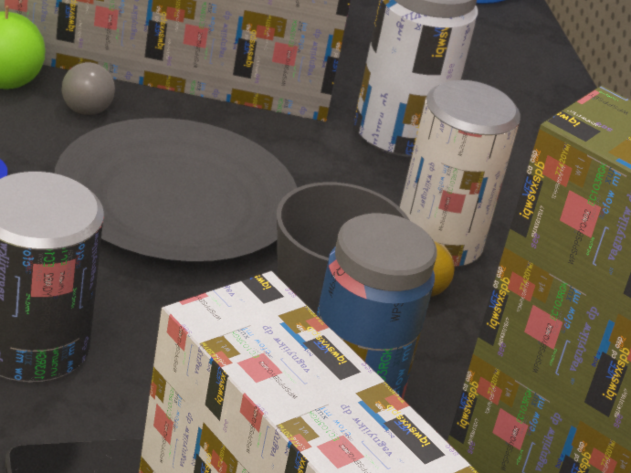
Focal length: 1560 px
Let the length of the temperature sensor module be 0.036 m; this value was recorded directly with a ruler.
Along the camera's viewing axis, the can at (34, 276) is 0.9 m out.
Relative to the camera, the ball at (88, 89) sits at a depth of 1.173 m.
